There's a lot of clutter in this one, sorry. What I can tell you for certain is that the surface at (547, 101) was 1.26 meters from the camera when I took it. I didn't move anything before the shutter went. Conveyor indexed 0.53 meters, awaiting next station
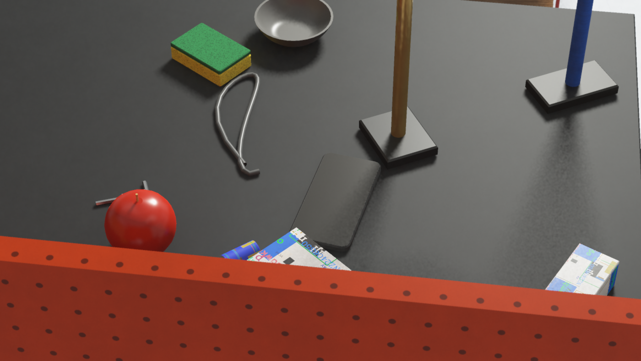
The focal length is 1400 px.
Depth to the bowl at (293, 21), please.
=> 1.36 meters
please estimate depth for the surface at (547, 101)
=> 1.26 meters
